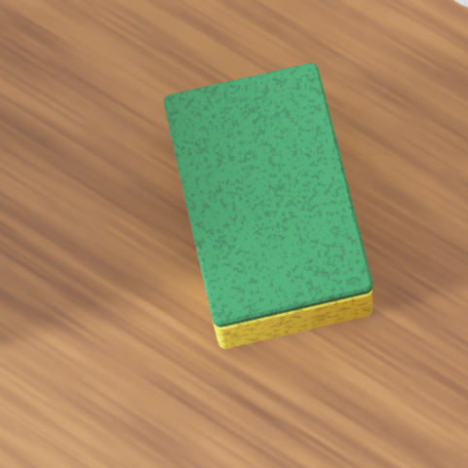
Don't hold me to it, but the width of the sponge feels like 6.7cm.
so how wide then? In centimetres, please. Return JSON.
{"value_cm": 5.9}

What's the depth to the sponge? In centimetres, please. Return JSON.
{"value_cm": 74.1}

